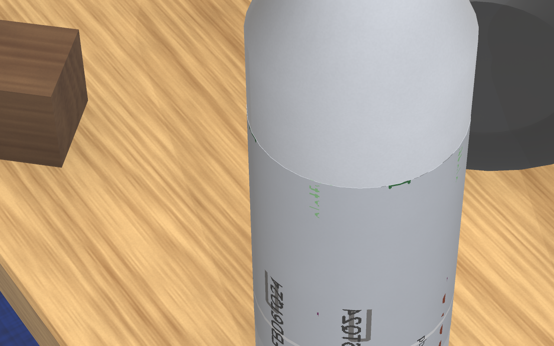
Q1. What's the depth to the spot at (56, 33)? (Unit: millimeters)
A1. The spot at (56, 33) sits about 763mm away.

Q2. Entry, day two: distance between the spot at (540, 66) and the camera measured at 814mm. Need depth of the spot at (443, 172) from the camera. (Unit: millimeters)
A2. That's 571mm.

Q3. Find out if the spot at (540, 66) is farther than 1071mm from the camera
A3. nope

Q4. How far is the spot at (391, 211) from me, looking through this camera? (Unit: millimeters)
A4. 569mm from the camera.

